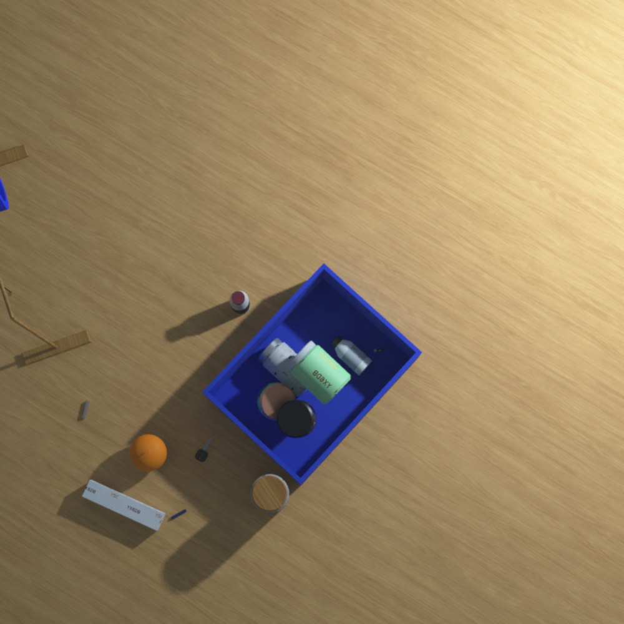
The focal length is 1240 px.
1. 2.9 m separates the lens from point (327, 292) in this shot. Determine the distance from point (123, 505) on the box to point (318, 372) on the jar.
0.54 m
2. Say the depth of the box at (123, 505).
2.78 m
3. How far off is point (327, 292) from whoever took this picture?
2.9 m
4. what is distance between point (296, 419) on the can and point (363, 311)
0.3 m
